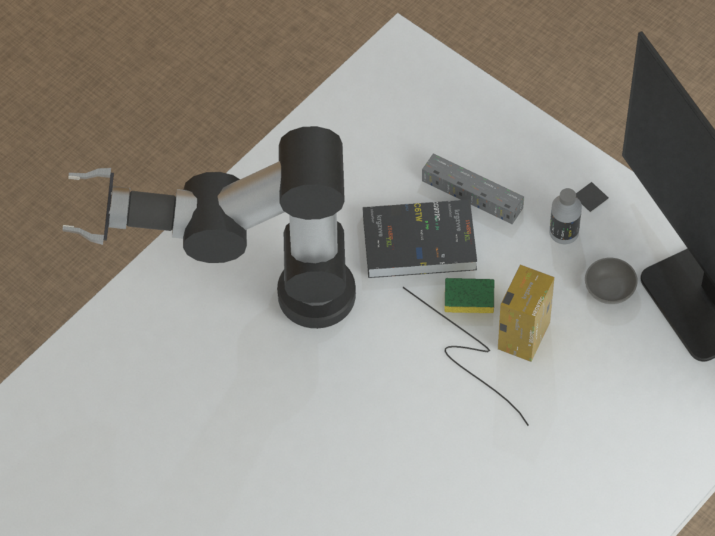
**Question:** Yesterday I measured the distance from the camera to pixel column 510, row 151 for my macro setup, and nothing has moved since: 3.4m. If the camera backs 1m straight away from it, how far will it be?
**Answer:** 4.4m

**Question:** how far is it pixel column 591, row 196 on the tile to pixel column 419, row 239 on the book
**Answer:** 0.25m

